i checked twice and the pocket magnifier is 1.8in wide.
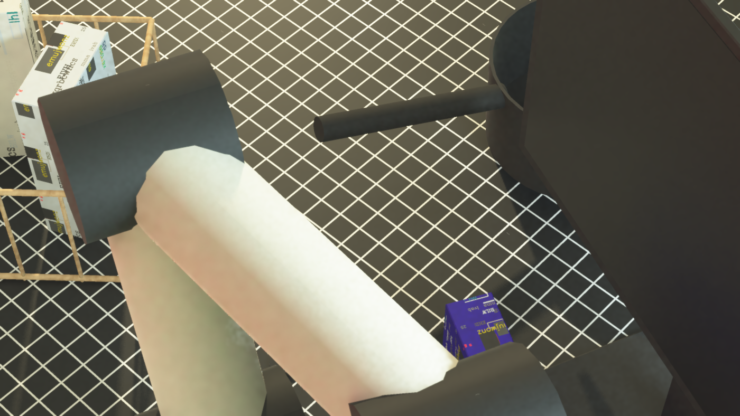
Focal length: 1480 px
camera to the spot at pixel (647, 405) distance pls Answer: Approx. 46.1in
